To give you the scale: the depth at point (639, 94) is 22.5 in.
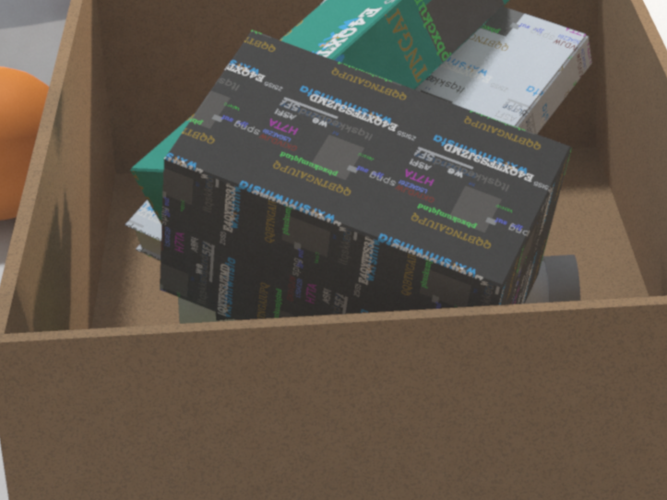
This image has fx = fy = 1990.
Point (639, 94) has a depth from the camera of 22.5 in.
